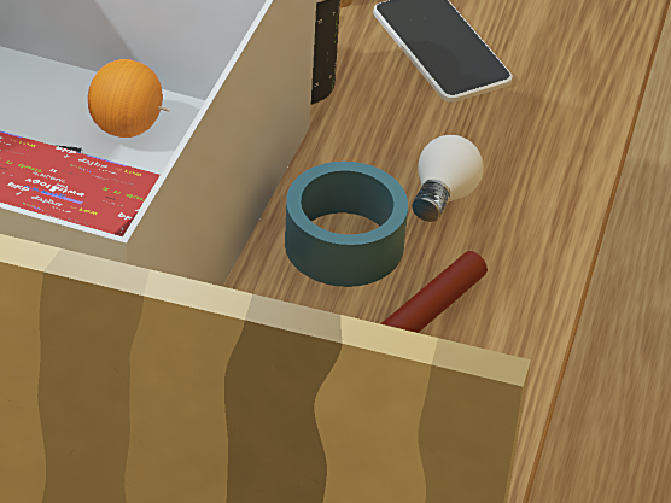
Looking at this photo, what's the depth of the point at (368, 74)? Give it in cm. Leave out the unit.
196
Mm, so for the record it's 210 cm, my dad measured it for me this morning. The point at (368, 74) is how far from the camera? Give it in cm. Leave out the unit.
210
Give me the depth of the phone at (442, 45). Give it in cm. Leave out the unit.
212
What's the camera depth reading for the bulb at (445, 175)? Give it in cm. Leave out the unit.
193
